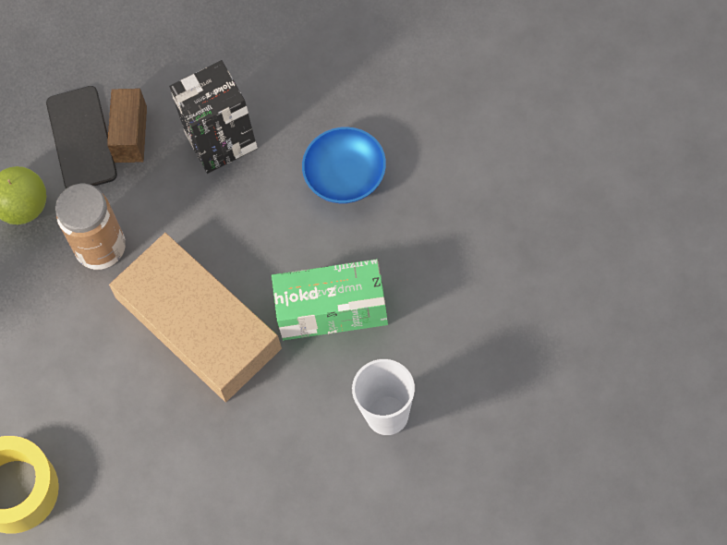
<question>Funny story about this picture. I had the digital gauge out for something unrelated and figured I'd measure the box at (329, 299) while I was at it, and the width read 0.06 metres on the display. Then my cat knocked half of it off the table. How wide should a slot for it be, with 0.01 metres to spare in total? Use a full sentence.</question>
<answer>Going by the figure you gave, it's 0.07 metres.</answer>
